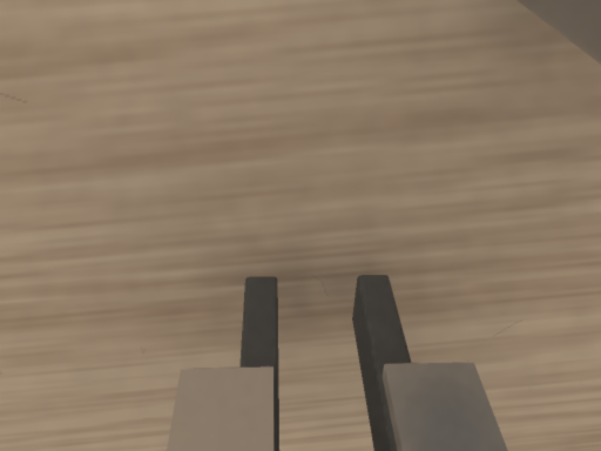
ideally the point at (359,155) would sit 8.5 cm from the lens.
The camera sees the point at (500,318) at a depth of 14.9 cm.
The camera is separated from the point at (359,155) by 11.8 cm.
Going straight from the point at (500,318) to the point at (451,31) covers 8.6 cm.
